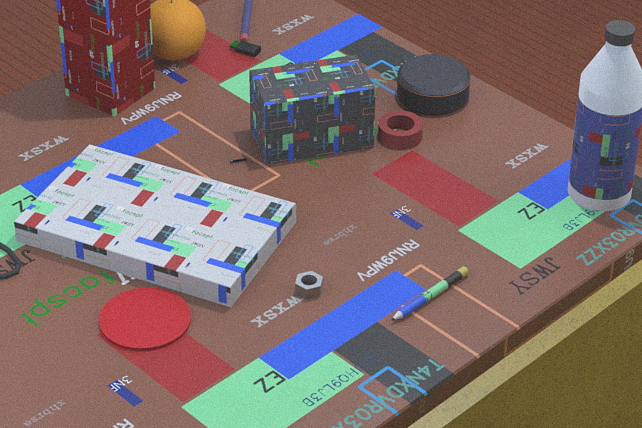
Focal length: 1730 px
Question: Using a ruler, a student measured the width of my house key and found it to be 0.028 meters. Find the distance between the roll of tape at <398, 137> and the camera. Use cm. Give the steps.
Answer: Real size ≈ 5.0 cm
Opposite edges: (378, 130), (422, 130)
Apparent size = 422 − 378 = 44 px
Distance from the camera = focal length × real size ÷ apparent size = 1730 × 5.0 ÷ 44 = 196.6 cm
